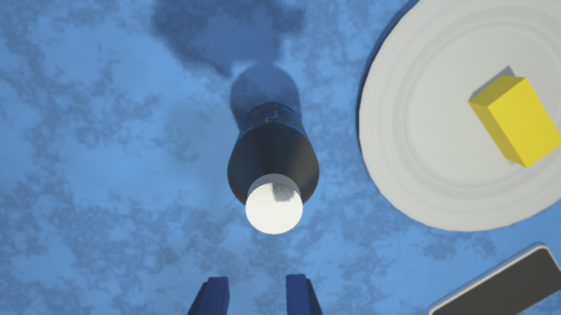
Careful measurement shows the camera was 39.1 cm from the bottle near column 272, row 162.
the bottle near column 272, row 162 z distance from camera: 39.1 cm
